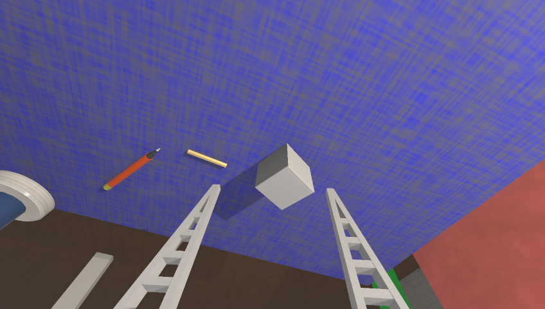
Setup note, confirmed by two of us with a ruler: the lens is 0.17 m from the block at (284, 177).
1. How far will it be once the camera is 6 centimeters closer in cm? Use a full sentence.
That comes to 11 centimeters.
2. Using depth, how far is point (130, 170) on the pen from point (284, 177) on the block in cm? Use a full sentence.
The distance from point (130, 170) on the pen to point (284, 177) on the block is 16.5 centimeters.
